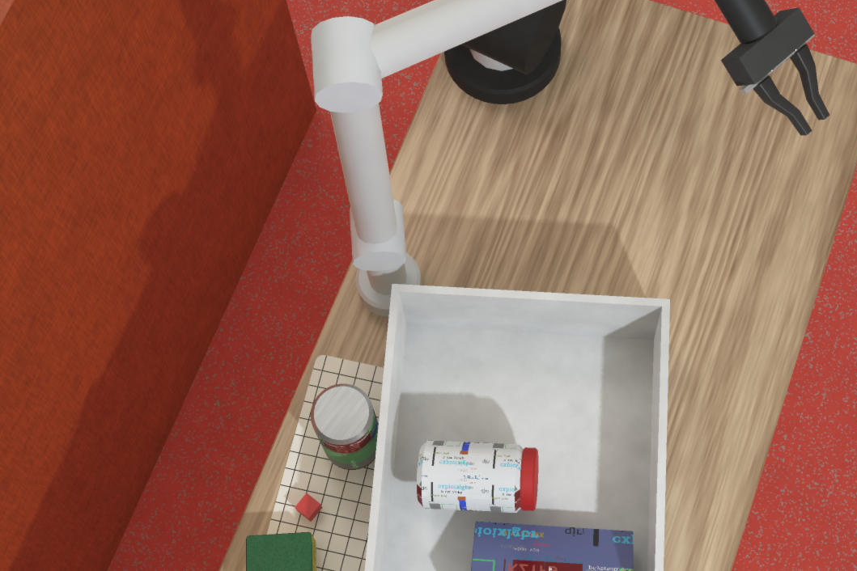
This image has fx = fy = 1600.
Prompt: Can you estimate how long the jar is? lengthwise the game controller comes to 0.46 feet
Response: roughly 0.4 feet

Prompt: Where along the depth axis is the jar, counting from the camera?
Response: roughly 5.4 feet

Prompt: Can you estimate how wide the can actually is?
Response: roughly 0.2 feet

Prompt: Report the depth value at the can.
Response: roughly 5.5 feet

